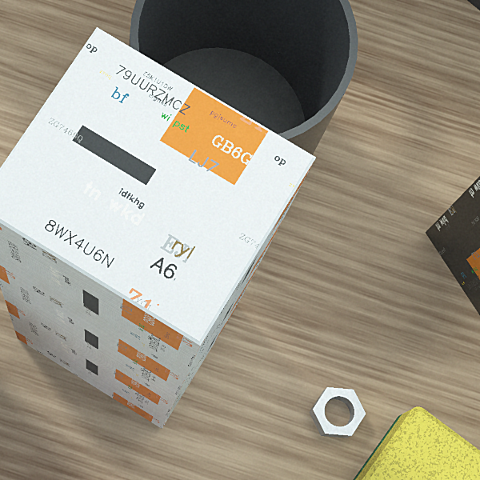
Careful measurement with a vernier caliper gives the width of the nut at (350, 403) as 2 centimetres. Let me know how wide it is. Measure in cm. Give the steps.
Actual size ≈ 2.0 cm (given)
So the width is 2.0 cm.
